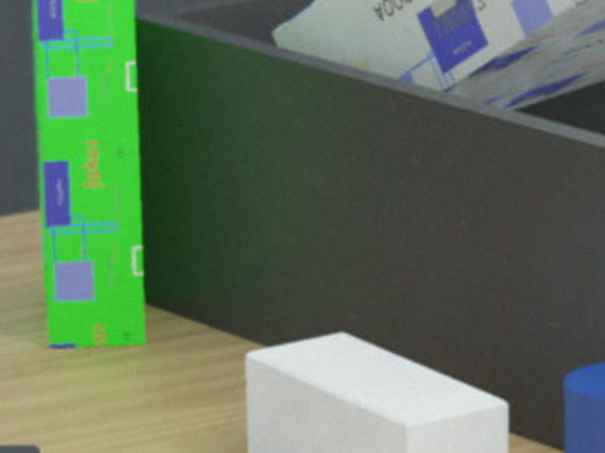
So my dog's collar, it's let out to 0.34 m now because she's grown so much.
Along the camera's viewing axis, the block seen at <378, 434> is 1.61 m out.
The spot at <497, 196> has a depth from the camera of 1.7 m.
